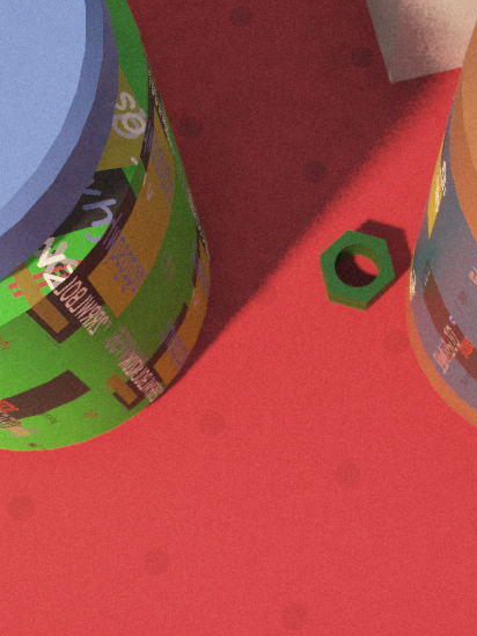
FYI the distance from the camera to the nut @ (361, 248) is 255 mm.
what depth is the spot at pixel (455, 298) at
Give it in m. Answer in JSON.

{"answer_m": 0.189}

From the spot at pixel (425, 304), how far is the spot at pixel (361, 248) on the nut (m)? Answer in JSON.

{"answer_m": 0.04}

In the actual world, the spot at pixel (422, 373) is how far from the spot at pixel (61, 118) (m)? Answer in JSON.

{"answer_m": 0.133}

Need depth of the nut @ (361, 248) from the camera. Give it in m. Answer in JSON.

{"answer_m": 0.255}

